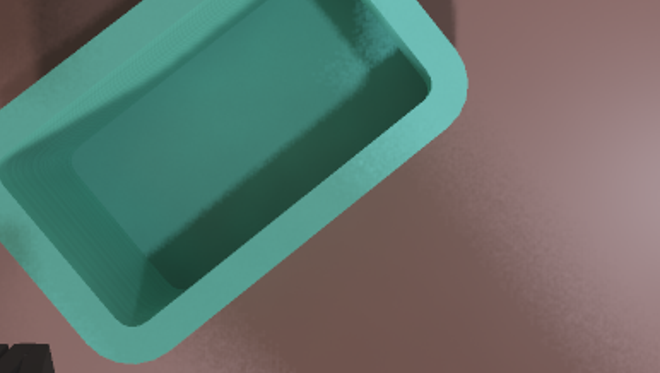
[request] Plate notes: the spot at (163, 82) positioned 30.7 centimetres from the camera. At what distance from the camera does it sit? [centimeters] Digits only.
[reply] 30.7
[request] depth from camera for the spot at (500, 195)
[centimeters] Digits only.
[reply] 30.4
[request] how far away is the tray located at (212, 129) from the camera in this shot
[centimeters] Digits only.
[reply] 30.7
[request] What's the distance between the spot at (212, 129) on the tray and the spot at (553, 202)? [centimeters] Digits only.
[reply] 11.9
